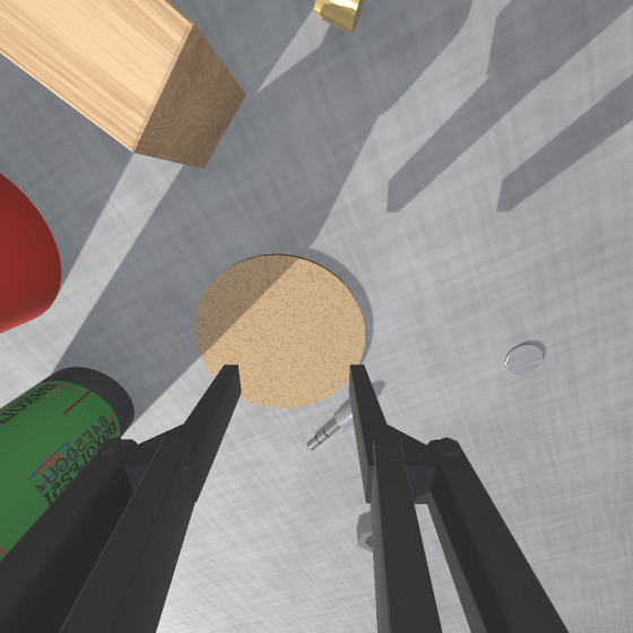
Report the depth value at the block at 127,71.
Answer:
Roughly 77 mm.
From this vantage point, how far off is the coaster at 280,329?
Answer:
164 mm.
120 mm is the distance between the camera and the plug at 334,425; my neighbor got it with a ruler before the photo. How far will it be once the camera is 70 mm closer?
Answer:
Going by the figure you gave, it's 50 mm.
